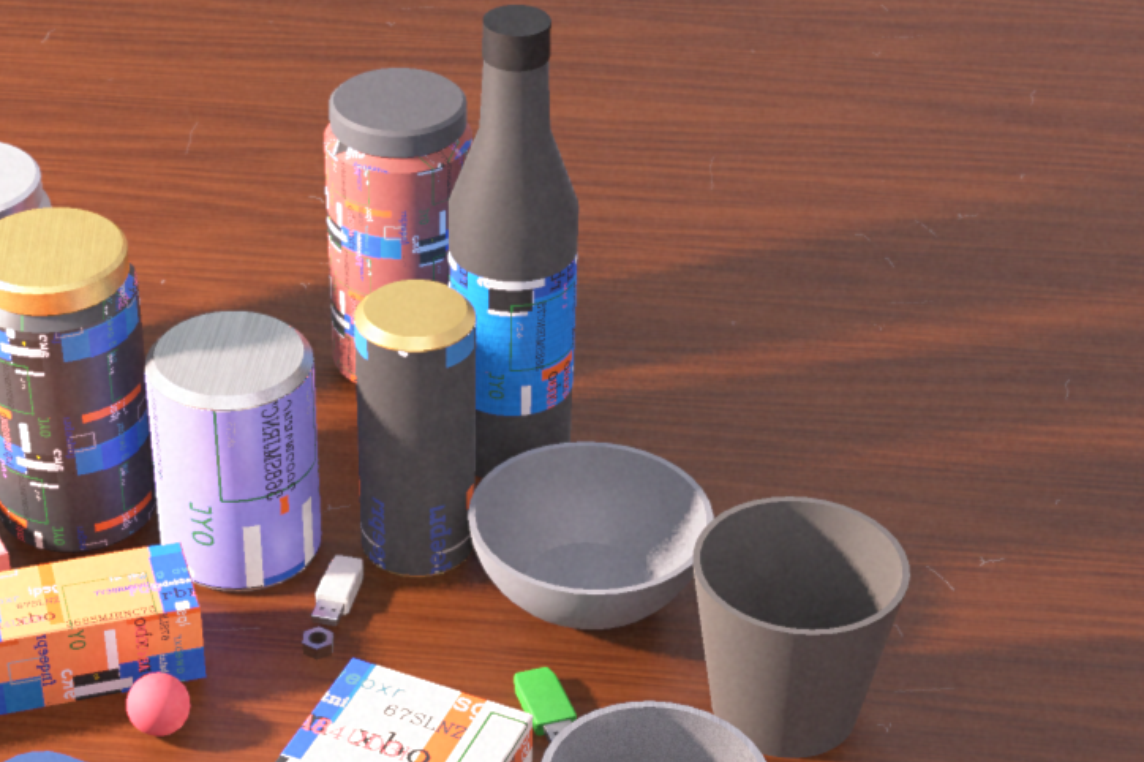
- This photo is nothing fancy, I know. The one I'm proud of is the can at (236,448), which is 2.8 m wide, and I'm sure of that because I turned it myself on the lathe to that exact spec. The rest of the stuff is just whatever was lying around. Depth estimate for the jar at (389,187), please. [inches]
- ~45 in
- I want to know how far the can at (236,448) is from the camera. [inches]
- ~41.3 in
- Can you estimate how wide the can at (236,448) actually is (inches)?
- About 2.8 in, going by the photo. Is 2.8 m a typo?
